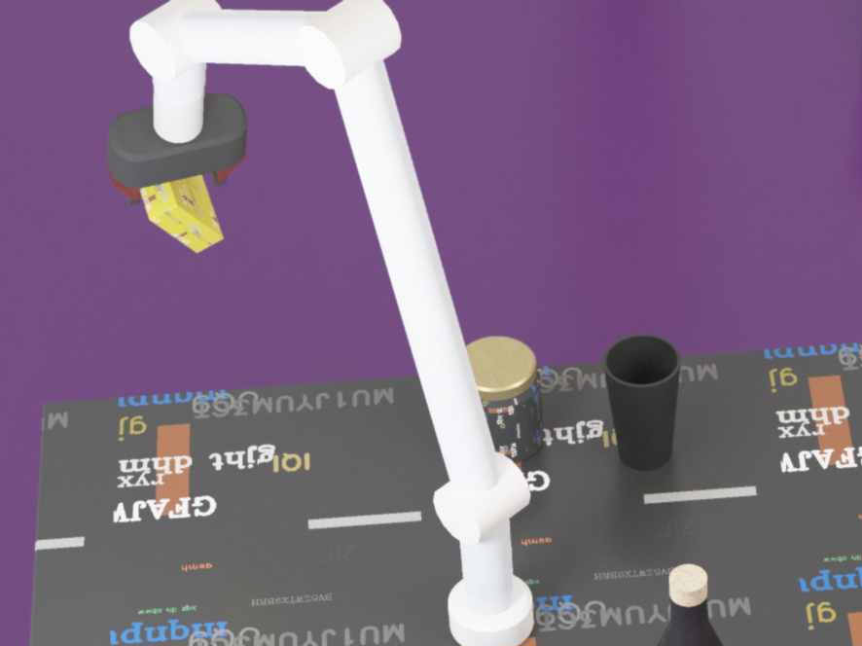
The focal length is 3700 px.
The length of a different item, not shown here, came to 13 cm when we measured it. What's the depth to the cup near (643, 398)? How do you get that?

Real span ≈ 12.5 cm
Edges: (642, 334), (642, 470)
Span in the image = 470 − 334 = 136 px
Depth = focal length × real span ÷ span in the image = 3700 × 12.5 ÷ 136 = 340.1 cm
